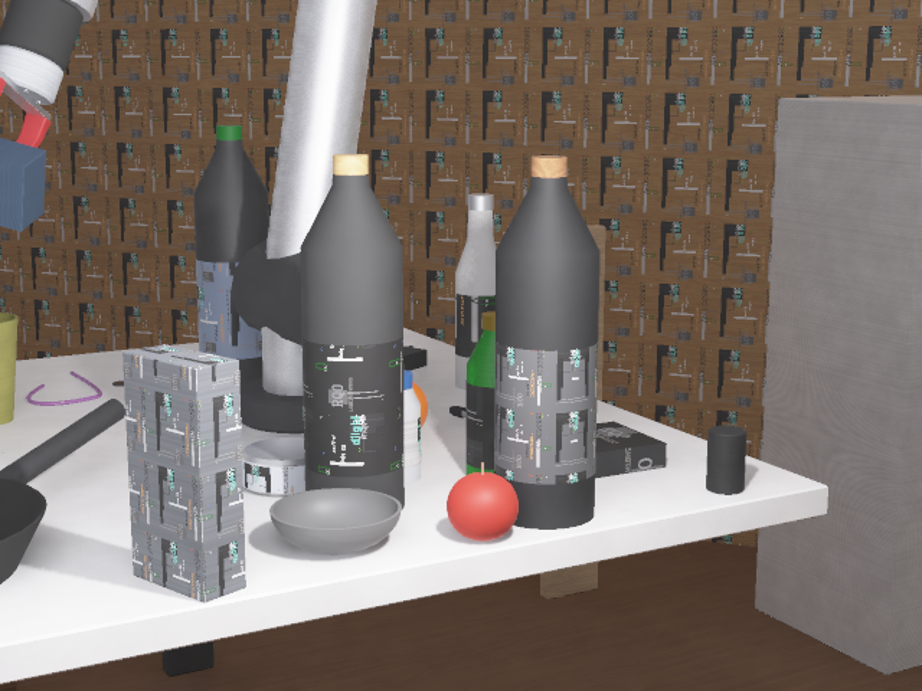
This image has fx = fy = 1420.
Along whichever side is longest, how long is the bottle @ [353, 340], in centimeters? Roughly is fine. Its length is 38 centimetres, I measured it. 38 centimetres
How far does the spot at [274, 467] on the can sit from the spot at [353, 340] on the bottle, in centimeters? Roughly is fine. roughly 22 centimetres
